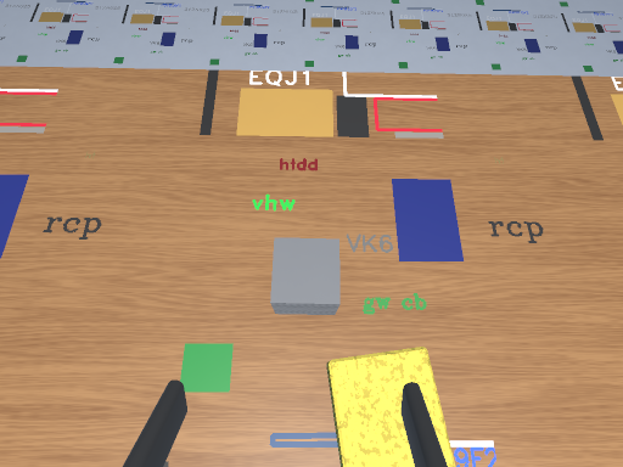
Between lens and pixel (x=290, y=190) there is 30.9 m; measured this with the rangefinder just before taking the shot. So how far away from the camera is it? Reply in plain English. That 30.9 m doesn't fit this picture. I'd estimate 30.9 centimeters.
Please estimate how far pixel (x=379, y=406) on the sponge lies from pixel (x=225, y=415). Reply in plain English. My estimate is 10.4 centimeters.
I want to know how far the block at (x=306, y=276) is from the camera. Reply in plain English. The block at (x=306, y=276) sits about 23.5 centimeters away.
